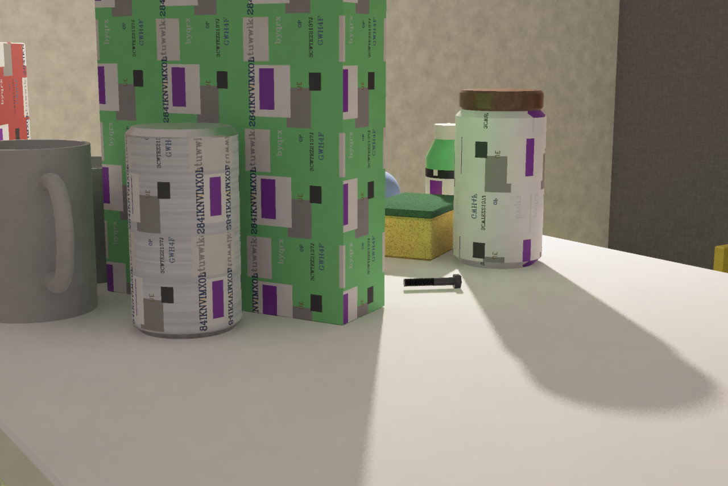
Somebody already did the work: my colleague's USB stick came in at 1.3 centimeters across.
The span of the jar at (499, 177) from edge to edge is 7 centimeters.
